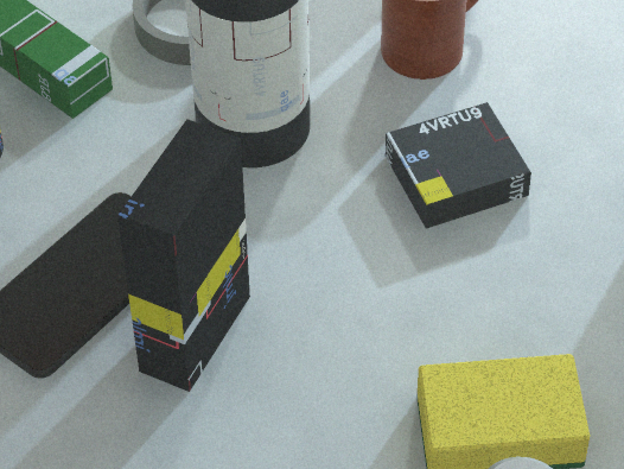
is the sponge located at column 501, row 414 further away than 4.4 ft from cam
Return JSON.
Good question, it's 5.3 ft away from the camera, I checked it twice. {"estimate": true}
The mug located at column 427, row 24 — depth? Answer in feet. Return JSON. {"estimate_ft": 6.1}
